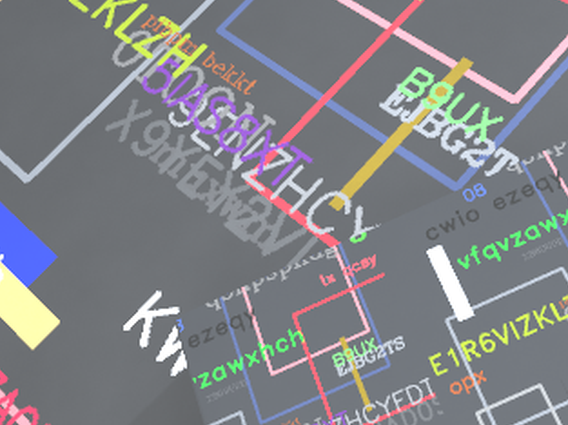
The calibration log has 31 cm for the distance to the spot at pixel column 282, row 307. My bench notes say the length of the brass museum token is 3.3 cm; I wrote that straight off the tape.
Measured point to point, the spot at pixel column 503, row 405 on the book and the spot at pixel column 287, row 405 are 7.3 cm apart.
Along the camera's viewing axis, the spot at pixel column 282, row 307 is 31 cm out.
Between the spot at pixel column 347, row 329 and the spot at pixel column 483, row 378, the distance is 5.1 cm.
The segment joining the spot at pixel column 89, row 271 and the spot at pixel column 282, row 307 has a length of 11 cm.
